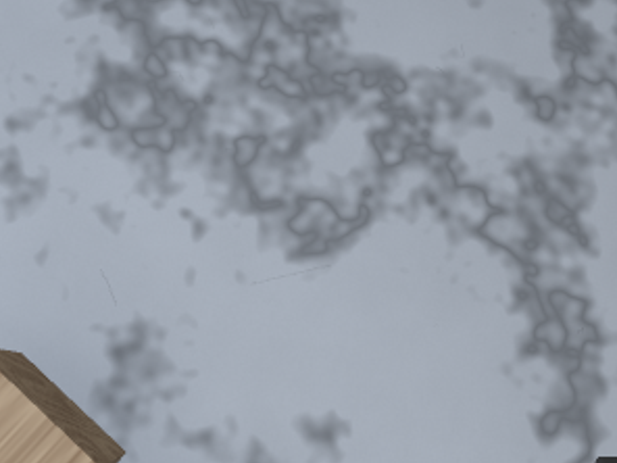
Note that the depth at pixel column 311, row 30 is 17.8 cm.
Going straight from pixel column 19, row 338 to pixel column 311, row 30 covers 10.2 cm.
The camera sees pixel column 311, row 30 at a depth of 17.8 cm.
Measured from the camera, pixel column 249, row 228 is 16.5 cm away.
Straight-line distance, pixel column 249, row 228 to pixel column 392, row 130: 4.3 cm.
